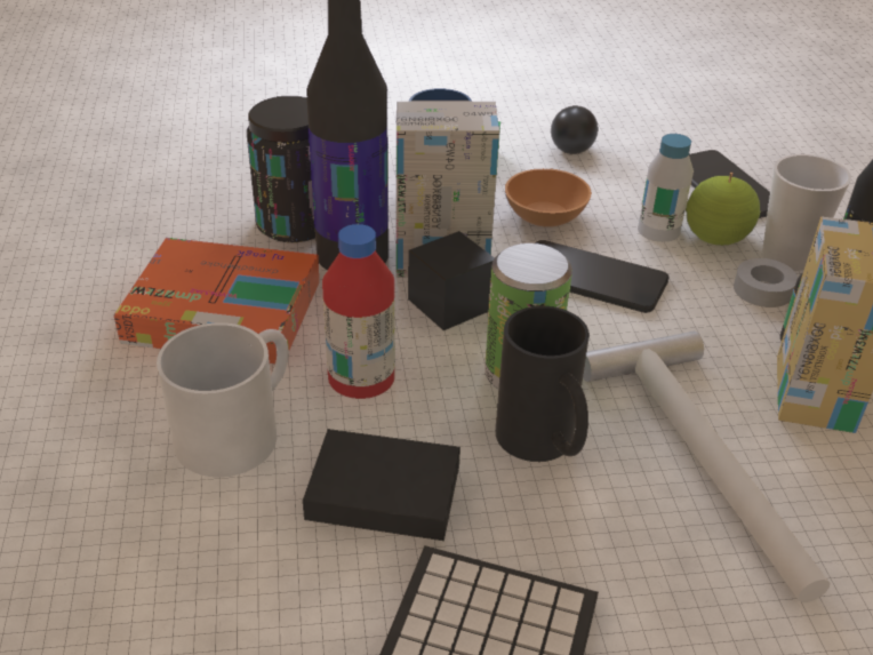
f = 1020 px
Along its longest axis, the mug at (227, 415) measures 12.4 cm.
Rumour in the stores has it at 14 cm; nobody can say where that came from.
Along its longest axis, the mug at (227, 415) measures 12.4 cm.
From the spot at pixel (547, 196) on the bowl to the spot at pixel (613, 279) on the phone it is 16.7 cm.
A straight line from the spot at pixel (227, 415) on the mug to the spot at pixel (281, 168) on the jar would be 33.6 cm long.
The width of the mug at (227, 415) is 8.8 cm.
